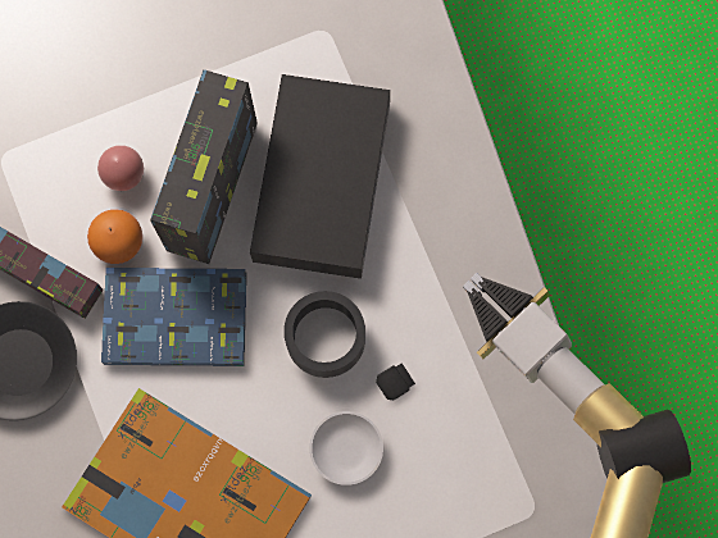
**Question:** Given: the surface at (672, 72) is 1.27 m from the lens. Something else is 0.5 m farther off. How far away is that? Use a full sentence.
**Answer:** That comes to 1.77 m.

